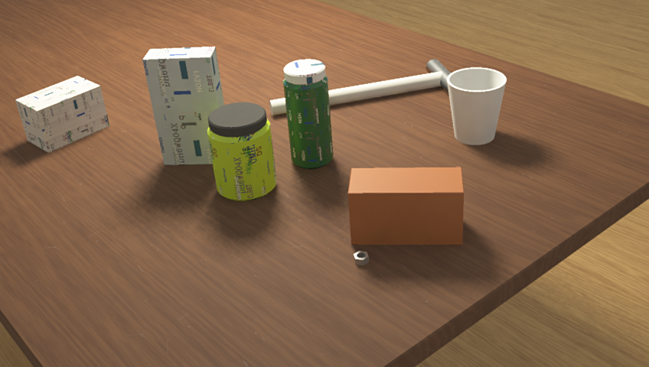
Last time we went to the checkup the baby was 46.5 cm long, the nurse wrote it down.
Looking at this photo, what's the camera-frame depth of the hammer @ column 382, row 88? 128 cm
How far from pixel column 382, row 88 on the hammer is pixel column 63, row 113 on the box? 51.2 cm
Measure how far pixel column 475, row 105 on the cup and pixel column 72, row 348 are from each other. 62.2 cm
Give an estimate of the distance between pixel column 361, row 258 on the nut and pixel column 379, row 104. 41.9 cm
